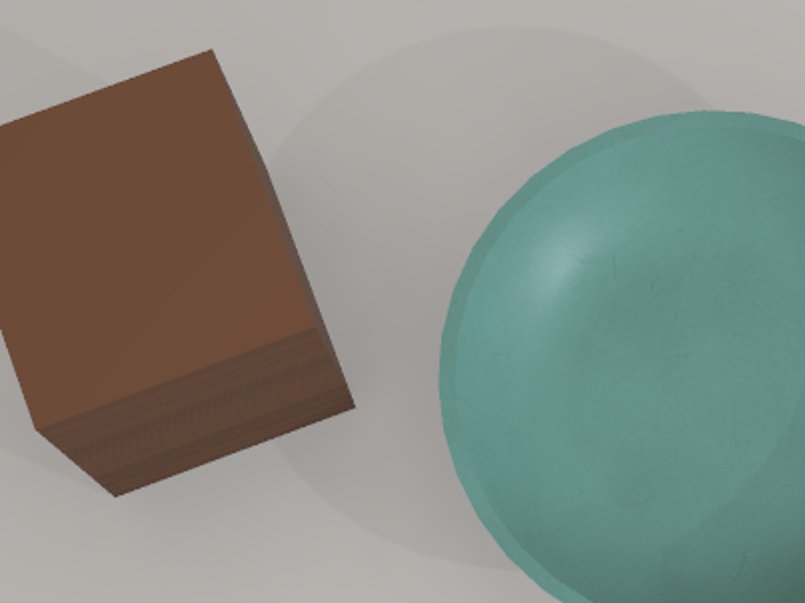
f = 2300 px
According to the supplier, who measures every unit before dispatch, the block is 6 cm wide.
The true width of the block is 6 cm.
